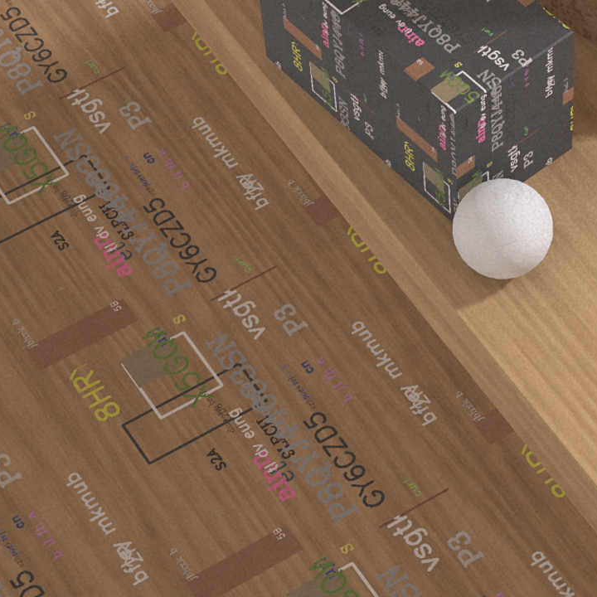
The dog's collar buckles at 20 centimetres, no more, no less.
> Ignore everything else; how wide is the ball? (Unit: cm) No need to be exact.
about 4 centimetres
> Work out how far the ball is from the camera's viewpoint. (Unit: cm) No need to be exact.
about 107 centimetres
